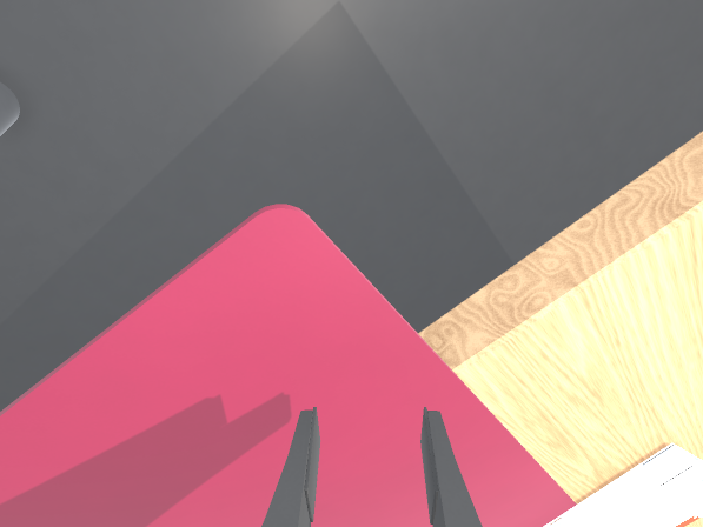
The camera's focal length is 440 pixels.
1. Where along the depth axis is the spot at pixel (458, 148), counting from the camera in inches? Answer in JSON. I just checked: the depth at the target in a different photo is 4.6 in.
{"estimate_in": 43.3}
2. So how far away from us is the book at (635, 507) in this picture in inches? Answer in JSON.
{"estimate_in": 10.6}
